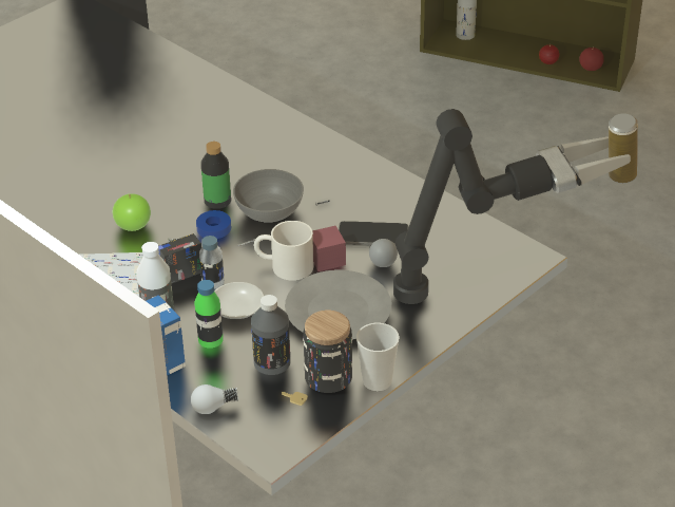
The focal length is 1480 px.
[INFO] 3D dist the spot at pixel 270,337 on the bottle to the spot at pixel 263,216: 42 centimeters
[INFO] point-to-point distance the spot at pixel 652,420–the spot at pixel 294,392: 119 centimeters
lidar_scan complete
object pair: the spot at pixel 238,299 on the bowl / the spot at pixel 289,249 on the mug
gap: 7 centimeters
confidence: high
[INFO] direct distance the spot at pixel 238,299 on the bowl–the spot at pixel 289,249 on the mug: 7 centimeters
